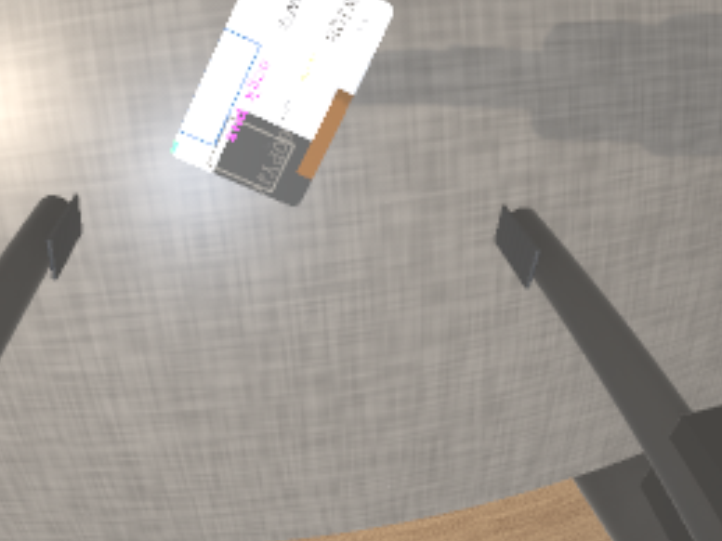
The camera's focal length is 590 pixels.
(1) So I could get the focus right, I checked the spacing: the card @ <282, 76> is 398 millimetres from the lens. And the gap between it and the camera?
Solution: 398 millimetres
